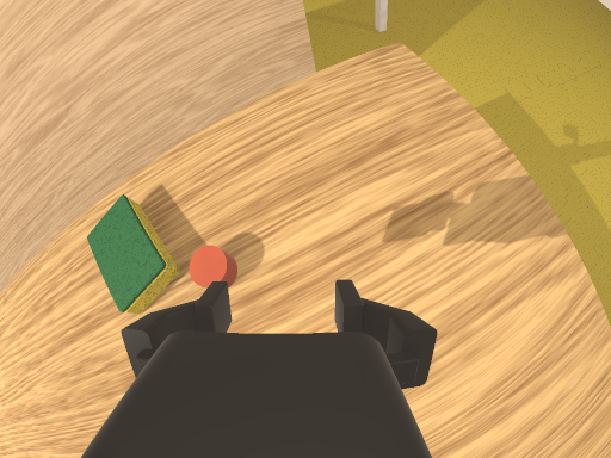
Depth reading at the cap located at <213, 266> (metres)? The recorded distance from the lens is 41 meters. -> Roughly 0.227 meters. The 41 meters figure must have the wrong number or unit.
